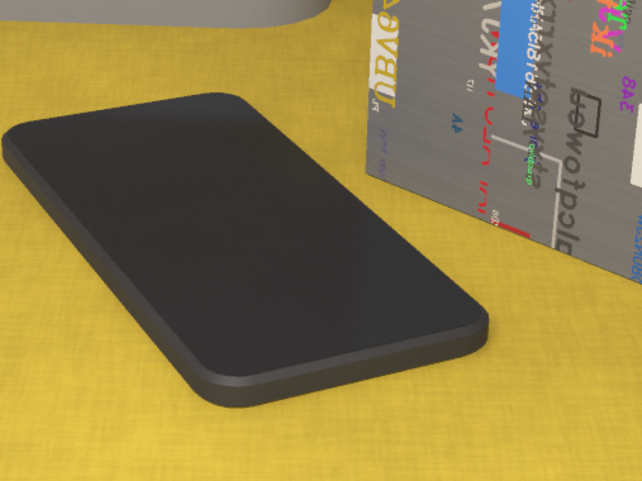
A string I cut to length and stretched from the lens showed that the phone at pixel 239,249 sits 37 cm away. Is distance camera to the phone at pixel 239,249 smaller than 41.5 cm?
yep
